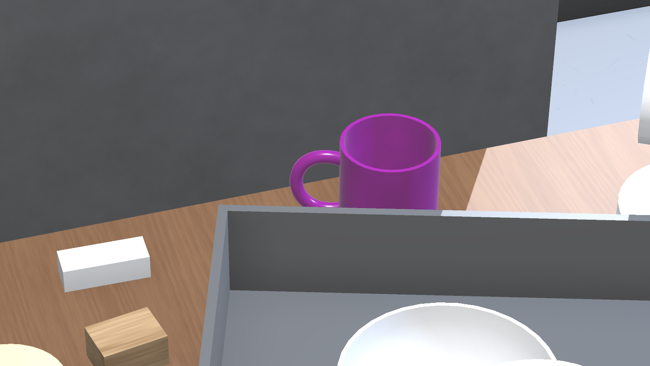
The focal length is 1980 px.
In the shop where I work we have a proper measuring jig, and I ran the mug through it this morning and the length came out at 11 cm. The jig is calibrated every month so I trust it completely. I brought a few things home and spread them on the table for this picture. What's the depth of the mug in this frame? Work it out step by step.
Physical span ~ 11.0 cm (from the question)
Edge pixels: (298, 158), (439, 162)
Apparent span = sqrt((439 - 298)**2 + (162 - 158)**2) = 141 px
Depth = focal length * physical span / apparent span = 1980 * 11.0 / 141 = 154.5 cm
